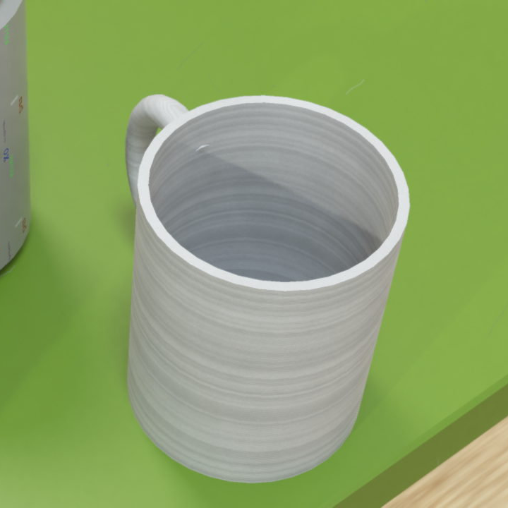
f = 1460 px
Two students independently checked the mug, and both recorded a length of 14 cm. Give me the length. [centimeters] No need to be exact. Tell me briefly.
14 cm.
